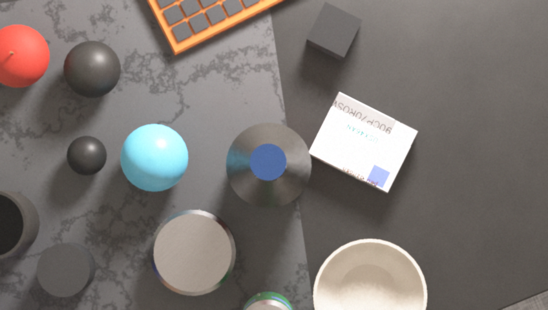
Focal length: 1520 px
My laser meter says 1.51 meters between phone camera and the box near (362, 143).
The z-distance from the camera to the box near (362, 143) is 1.51 meters.
